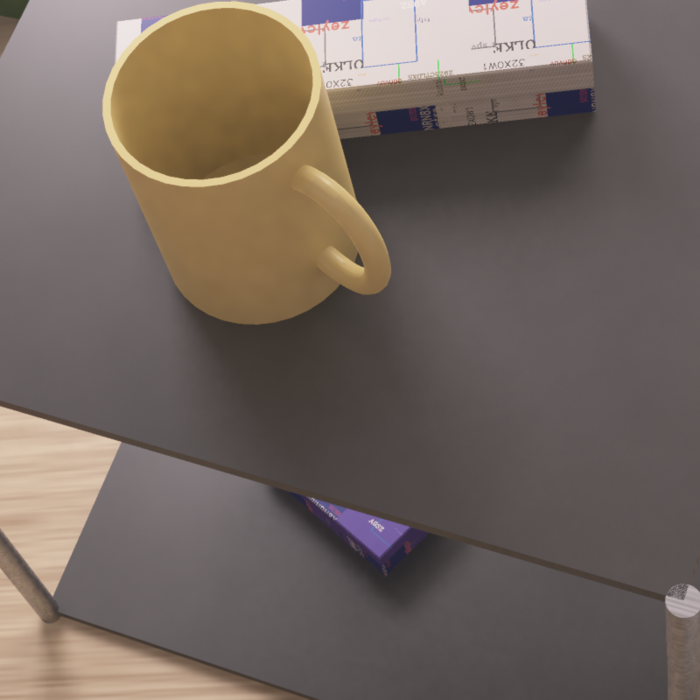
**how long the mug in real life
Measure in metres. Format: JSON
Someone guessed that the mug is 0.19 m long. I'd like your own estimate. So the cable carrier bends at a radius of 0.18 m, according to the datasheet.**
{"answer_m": 0.13}

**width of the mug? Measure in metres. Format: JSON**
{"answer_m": 0.078}

